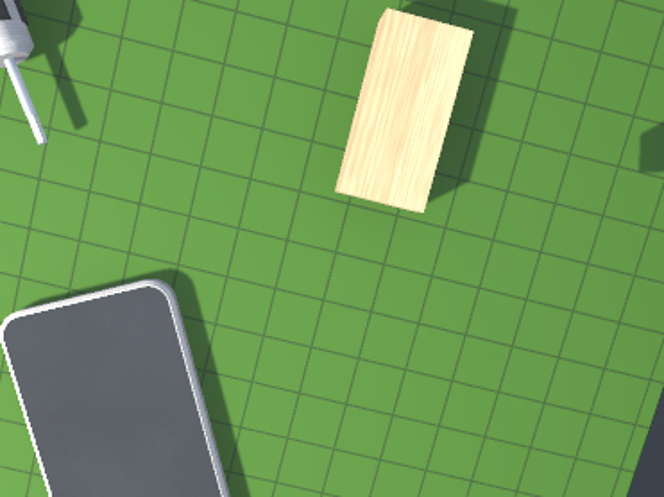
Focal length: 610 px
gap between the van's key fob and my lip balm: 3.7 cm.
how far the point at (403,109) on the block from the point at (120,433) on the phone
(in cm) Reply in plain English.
I get 16.2 cm.
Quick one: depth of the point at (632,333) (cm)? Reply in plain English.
25.4 cm or so.
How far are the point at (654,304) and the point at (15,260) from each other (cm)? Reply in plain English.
Around 25.2 cm.
